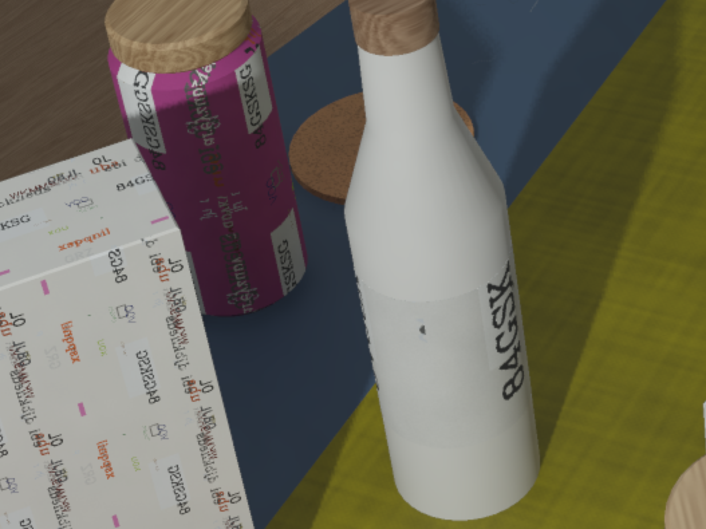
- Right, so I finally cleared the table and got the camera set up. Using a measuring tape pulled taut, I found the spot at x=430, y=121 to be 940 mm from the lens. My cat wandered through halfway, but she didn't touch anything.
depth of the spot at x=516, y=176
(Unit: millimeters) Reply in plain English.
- The camera is 1265mm from the spot at x=516, y=176.
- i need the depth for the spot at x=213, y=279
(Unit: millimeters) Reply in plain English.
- It's 1180mm away.
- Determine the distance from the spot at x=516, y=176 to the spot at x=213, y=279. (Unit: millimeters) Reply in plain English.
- 195mm
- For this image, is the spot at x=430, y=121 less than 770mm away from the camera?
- No
